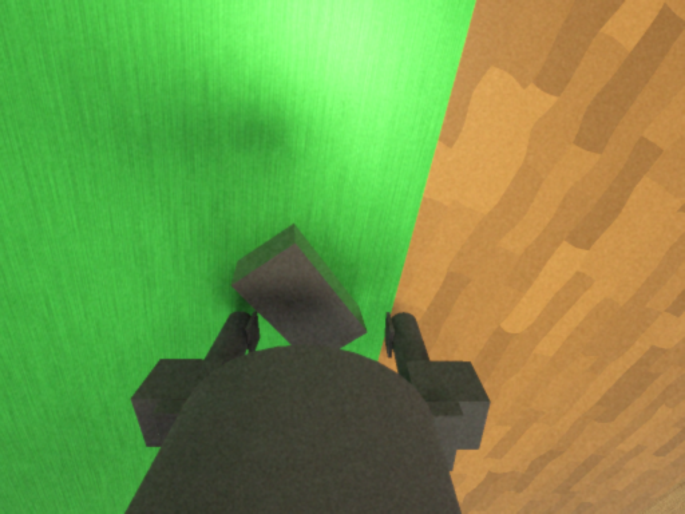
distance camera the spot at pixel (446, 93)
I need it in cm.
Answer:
Approximately 12.9 centimeters
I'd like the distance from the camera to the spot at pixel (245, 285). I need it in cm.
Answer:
Approximately 13.2 centimeters
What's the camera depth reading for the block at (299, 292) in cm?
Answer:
Approximately 13.7 centimeters
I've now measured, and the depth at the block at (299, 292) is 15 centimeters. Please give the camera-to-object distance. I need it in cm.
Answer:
15 centimeters
